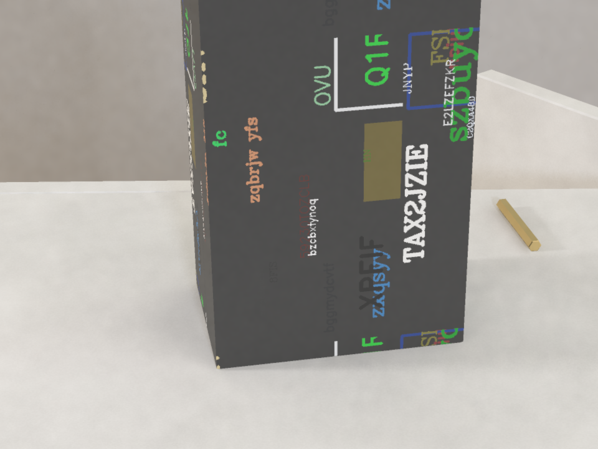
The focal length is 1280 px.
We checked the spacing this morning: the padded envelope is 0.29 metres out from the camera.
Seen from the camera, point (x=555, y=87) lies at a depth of 3.13 metres.
